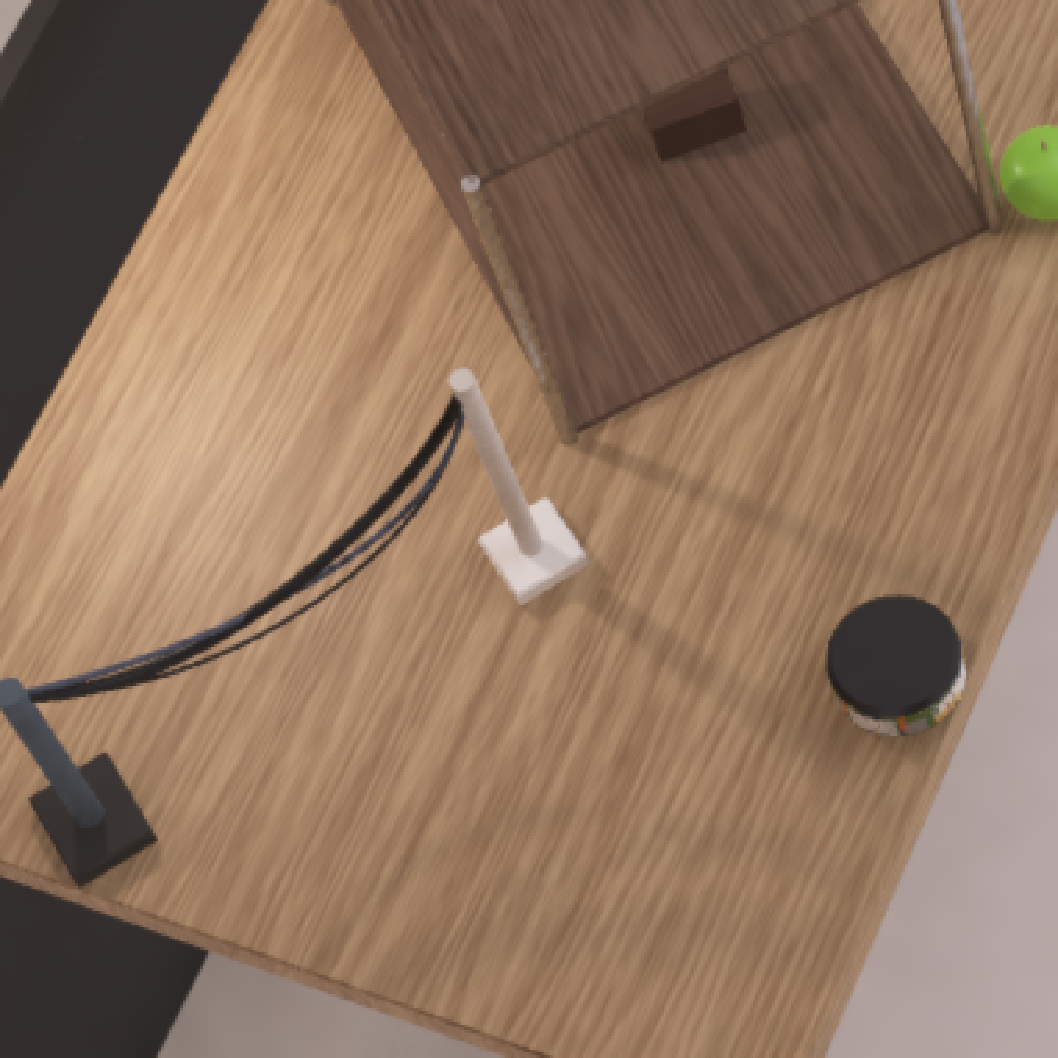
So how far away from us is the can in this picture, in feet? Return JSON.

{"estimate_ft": 9}

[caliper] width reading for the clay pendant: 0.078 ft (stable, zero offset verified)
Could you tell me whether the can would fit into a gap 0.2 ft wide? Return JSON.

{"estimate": false}

